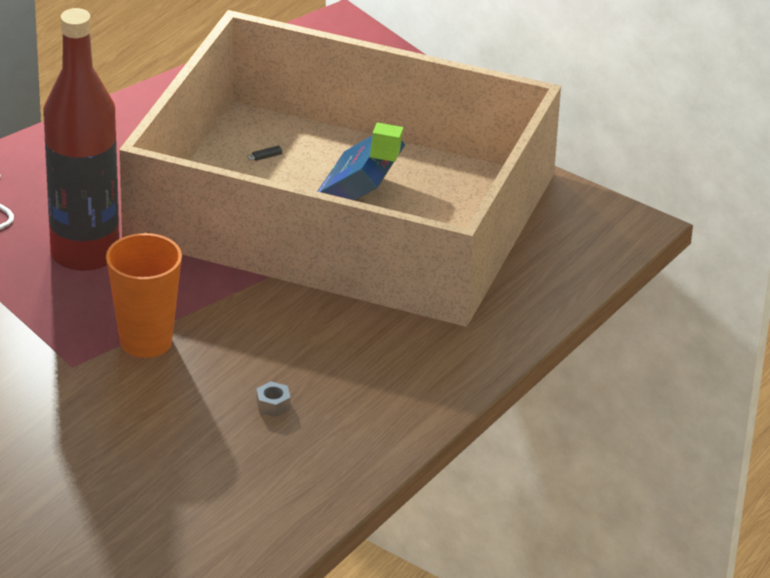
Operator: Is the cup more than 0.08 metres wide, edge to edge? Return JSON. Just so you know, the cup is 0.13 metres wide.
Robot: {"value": true}
